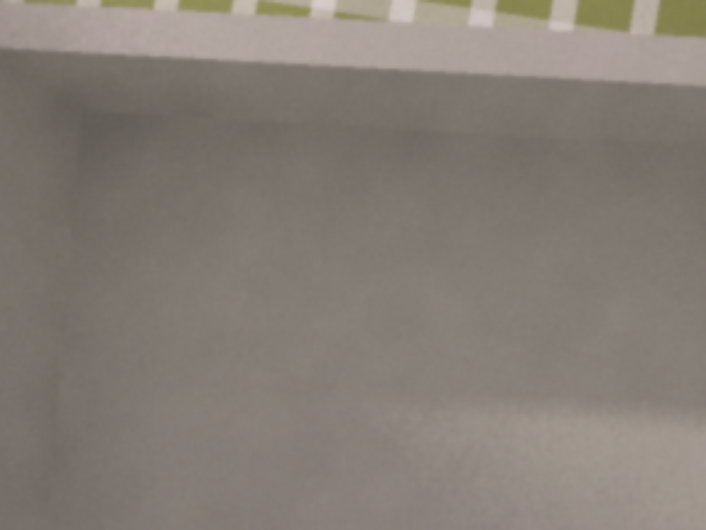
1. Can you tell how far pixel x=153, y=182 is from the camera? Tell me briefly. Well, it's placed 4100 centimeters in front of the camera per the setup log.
4100 centimeters can't be right. It looks like about 20.3 centimeters.
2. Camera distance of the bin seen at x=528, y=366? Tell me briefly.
Close to 19.5 centimeters.
